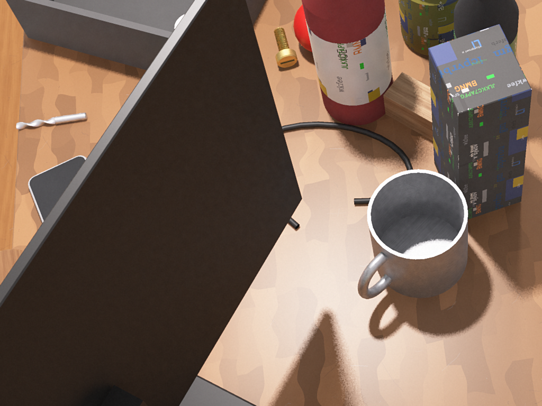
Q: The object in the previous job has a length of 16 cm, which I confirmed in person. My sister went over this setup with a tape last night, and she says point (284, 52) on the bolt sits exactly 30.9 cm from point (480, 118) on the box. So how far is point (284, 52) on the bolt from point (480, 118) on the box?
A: 30.9 cm
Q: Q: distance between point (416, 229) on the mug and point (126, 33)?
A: 35.7 cm
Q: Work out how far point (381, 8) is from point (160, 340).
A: 37.9 cm
